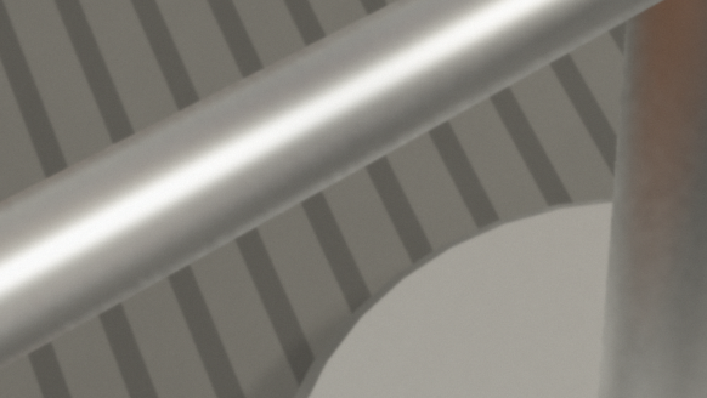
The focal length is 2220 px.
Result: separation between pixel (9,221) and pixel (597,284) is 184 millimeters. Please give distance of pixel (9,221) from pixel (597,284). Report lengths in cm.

18.4

